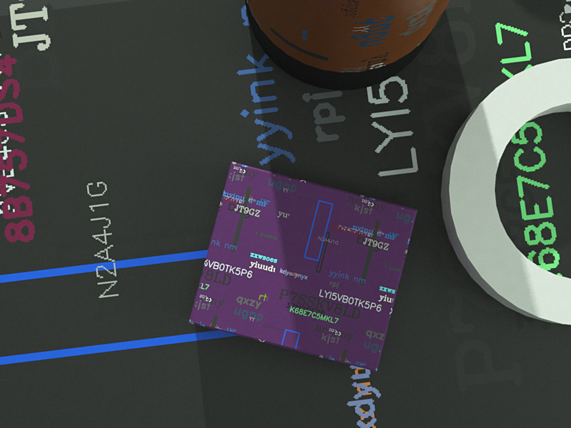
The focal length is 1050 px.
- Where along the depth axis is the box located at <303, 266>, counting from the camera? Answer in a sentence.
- It's roughly 0.44 meters from the lens.
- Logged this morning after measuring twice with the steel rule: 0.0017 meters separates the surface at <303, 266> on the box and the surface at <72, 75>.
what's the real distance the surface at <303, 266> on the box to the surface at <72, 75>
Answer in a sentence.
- 0.0017 meters can't be right. It looks like about 0.14 meters.
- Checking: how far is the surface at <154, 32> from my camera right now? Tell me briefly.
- Approximately 0.48 meters.
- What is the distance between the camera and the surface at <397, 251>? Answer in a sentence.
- It's roughly 0.44 meters from the lens.
